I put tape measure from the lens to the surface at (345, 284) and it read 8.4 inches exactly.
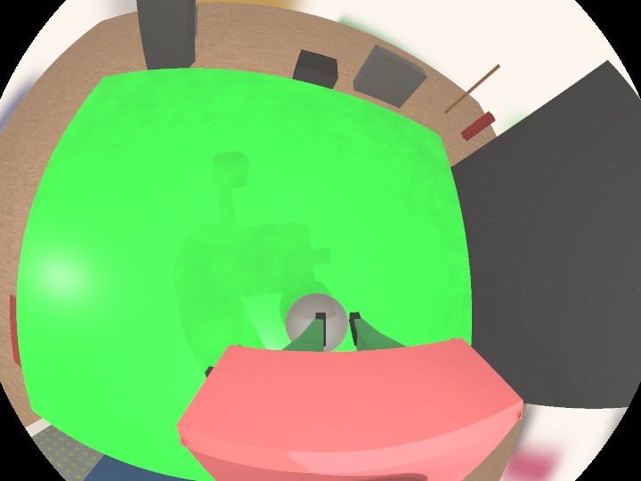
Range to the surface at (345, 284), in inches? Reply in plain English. From what you told me, 8.4 inches.
